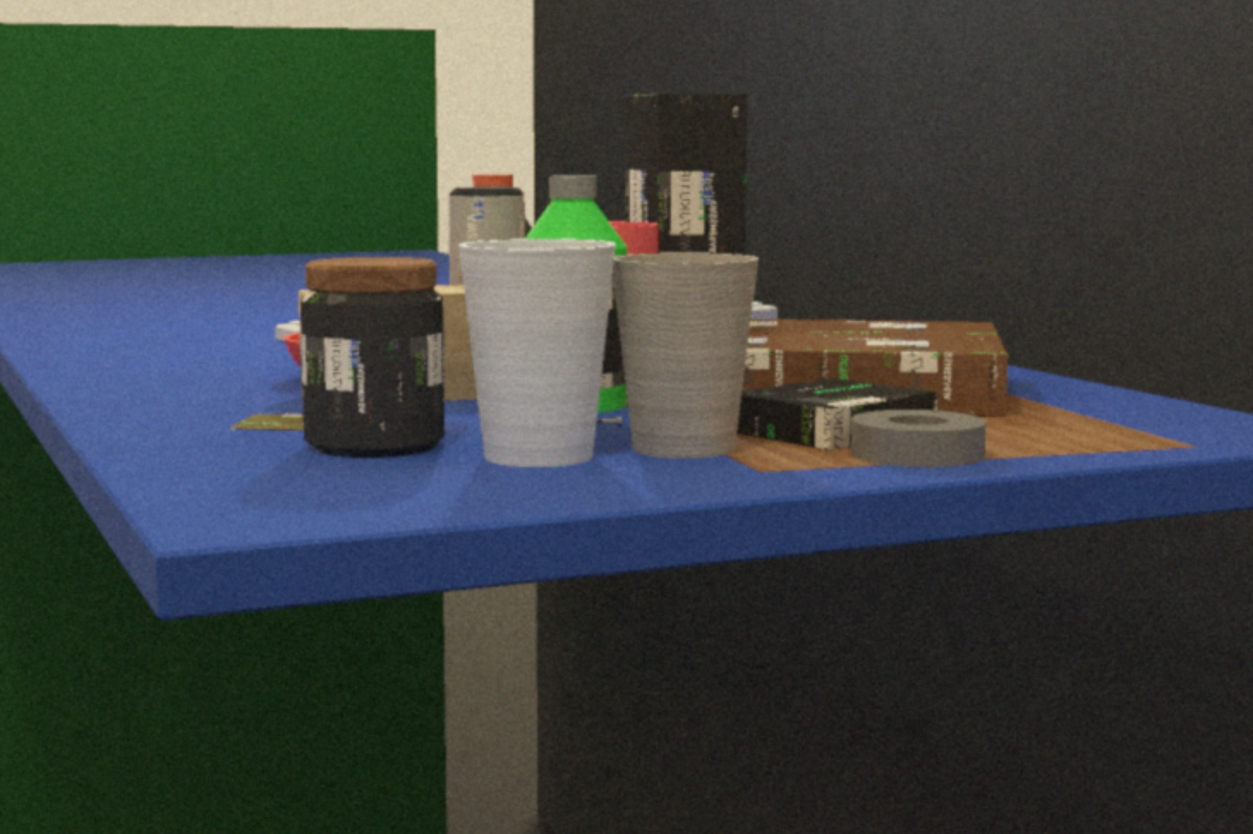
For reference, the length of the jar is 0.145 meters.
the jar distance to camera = 1.309 meters
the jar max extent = 0.145 meters
